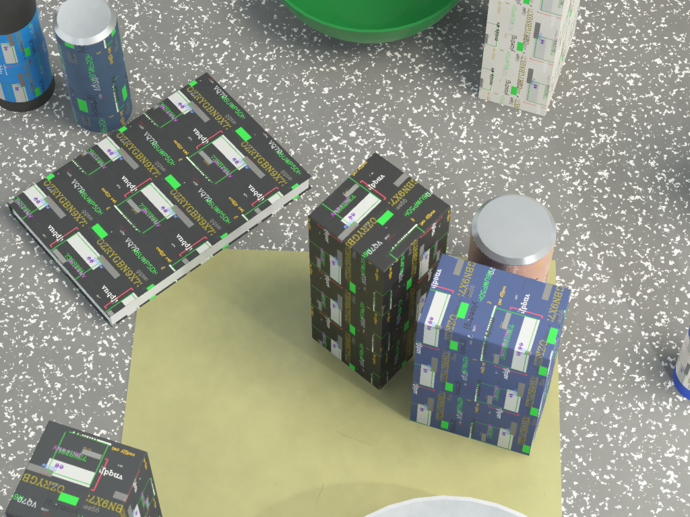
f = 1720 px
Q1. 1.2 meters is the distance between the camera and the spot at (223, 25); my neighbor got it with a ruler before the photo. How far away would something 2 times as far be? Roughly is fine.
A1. That comes to 2.4 meters.

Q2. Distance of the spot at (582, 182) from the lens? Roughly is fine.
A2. Depth: 1.13 meters.

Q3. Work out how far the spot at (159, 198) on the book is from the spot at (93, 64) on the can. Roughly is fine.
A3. Straight line: 0.1 meters.

